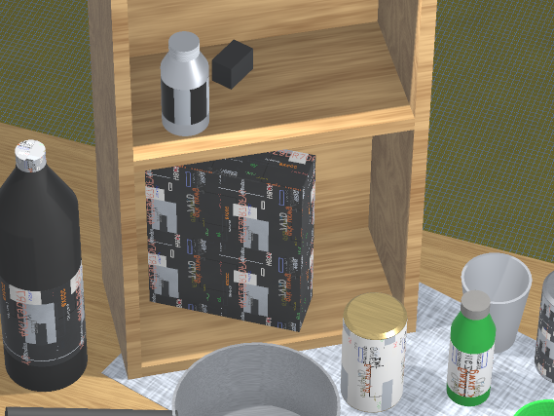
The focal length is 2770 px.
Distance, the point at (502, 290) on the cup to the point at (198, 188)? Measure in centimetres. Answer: ~36 centimetres.
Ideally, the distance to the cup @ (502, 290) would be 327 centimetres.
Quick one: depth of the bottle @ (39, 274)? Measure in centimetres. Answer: ~280 centimetres.
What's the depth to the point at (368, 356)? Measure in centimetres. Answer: ~284 centimetres.
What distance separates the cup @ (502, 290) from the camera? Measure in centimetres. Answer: ~297 centimetres.
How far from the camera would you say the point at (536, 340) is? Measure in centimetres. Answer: ~293 centimetres.
